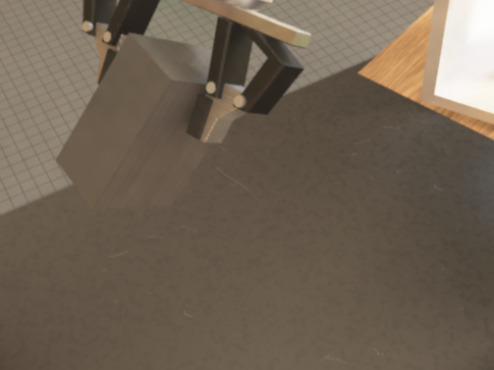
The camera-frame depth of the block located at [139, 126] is 31 cm.
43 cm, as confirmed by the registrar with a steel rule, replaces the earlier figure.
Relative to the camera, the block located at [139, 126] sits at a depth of 43 cm.
